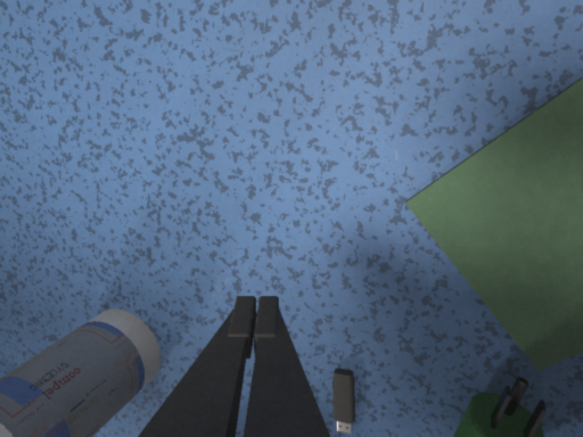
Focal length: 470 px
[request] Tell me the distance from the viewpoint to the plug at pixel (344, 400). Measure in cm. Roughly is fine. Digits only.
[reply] 23
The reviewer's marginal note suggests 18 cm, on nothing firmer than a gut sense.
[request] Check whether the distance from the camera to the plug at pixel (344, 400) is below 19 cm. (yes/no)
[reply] No.
